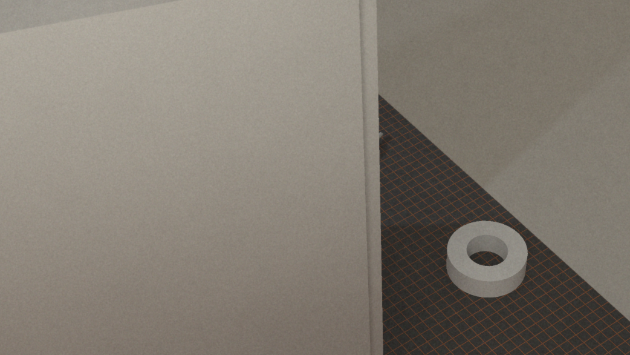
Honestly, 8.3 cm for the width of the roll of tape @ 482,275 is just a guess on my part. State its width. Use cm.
6
